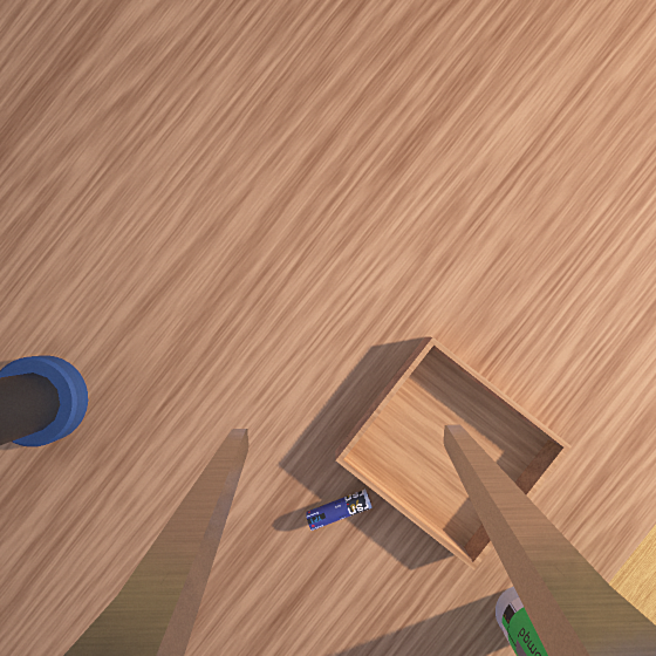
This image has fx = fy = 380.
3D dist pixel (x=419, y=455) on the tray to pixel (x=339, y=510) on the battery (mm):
98
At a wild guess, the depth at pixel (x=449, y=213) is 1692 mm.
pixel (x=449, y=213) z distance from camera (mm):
390
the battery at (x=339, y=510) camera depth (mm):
372
